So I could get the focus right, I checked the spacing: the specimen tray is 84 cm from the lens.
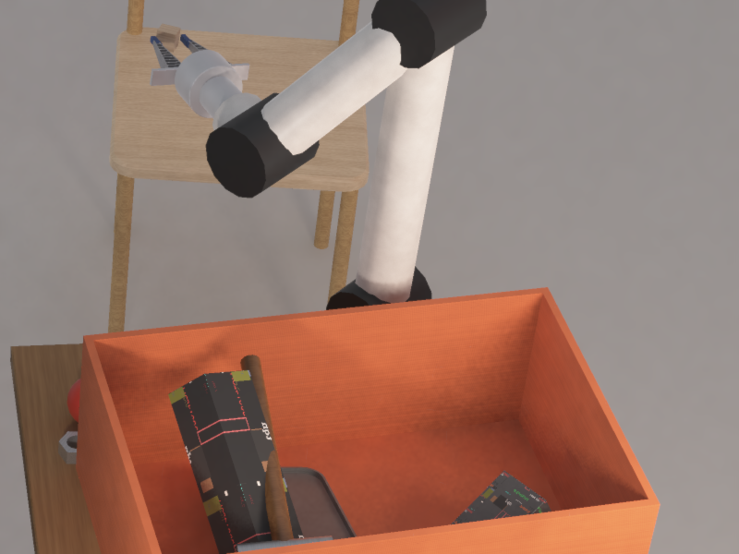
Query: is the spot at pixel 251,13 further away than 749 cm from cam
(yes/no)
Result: no
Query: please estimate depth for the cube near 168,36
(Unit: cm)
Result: 354 cm
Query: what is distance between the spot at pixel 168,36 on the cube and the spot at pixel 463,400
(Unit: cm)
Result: 61 cm
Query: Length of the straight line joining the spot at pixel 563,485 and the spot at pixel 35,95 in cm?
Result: 230 cm
